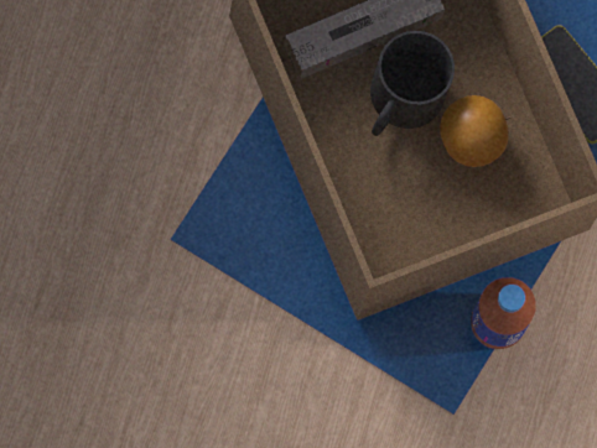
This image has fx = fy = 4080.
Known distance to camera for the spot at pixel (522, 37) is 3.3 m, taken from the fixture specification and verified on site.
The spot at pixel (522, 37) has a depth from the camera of 3.3 m.
